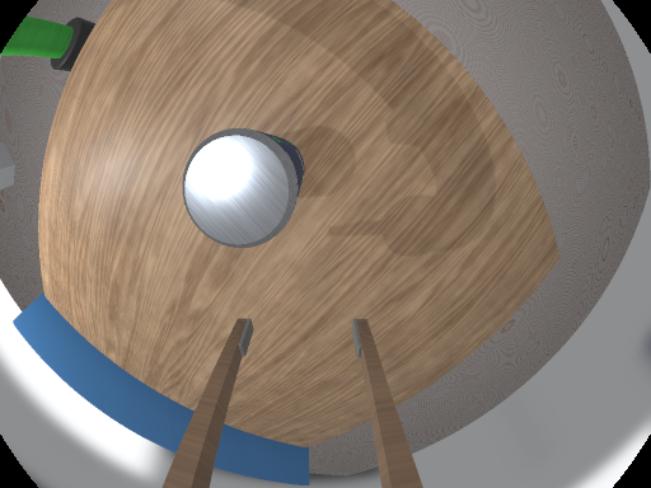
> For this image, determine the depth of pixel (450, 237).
About 264 millimetres.
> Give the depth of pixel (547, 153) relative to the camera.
About 973 millimetres.
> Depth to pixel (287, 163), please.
About 110 millimetres.
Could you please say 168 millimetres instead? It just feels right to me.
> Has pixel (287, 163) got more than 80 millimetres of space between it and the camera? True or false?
True.
